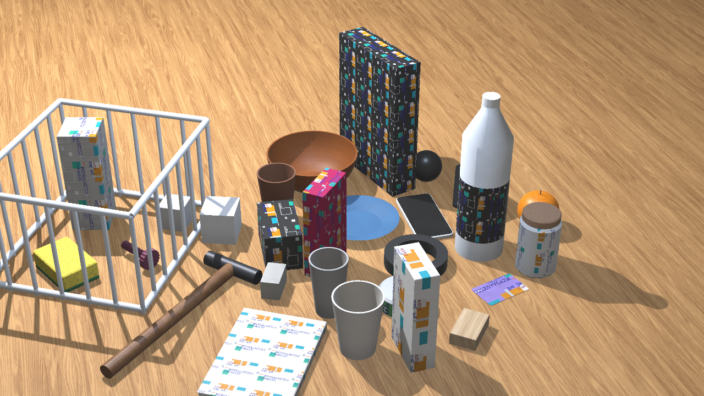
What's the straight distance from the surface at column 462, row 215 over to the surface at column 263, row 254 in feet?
1.2 ft

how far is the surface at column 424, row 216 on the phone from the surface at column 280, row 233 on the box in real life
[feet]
1 ft

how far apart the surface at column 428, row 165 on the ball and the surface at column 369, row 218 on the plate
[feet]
0.6 ft

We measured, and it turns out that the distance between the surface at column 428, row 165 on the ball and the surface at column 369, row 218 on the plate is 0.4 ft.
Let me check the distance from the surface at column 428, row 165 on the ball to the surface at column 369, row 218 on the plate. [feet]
0.4 ft

